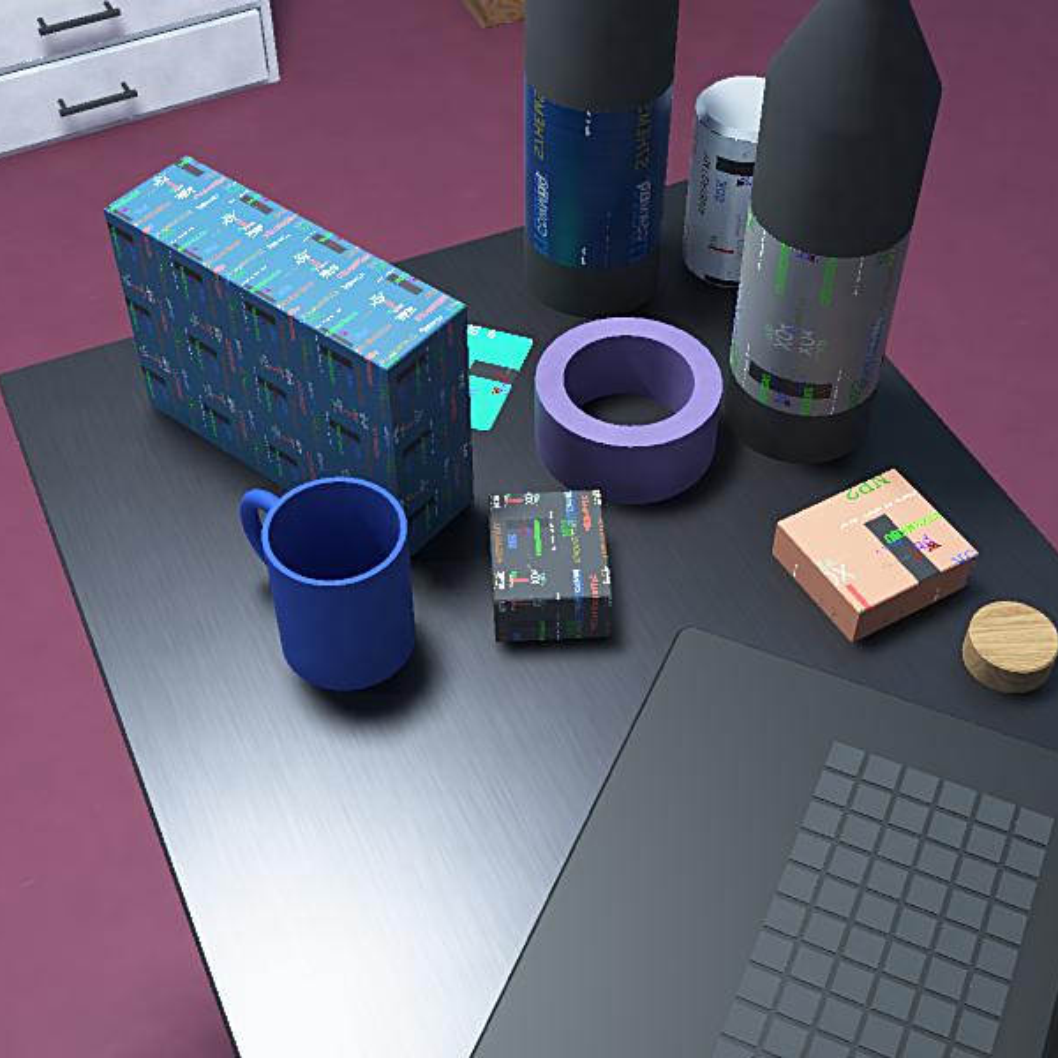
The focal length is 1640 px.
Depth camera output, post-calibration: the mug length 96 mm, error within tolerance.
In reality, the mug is 60 mm wide.
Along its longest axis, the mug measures 96 mm.
